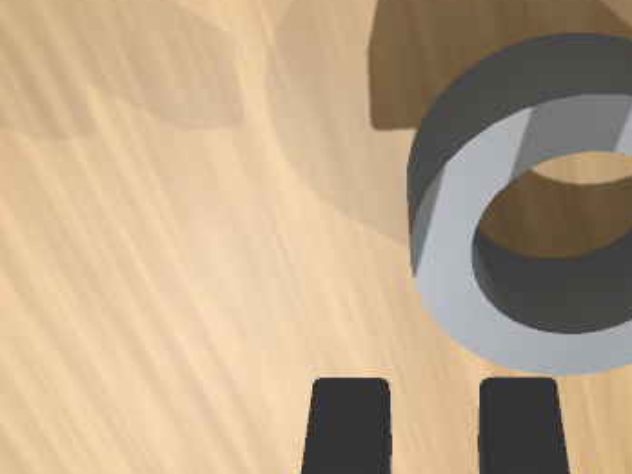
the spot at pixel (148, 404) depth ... 185 millimeters
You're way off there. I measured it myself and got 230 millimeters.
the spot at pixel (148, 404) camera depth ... 230 millimeters
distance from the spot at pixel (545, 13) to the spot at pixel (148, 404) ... 125 millimeters
